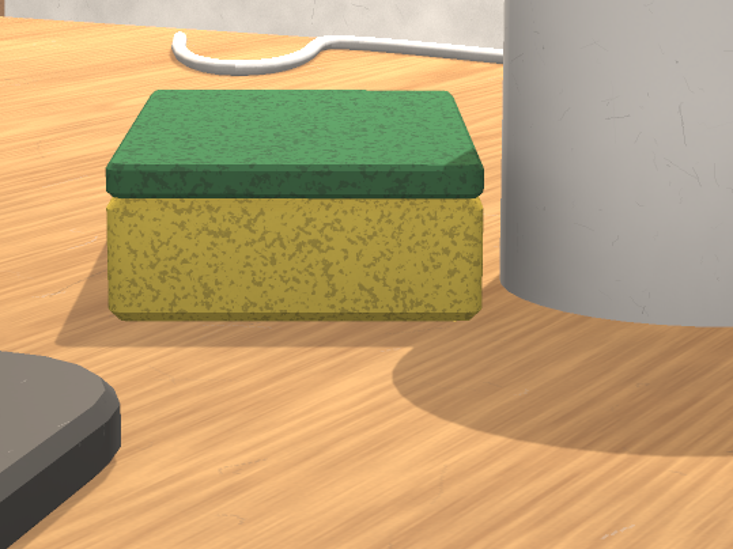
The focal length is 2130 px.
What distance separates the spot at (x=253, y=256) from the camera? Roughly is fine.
About 37 centimetres.
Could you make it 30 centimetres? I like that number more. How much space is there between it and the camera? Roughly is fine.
About 37 centimetres.
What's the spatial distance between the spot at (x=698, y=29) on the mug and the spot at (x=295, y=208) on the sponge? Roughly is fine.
About 8 centimetres.
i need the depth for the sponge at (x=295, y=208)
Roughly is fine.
About 37 centimetres.
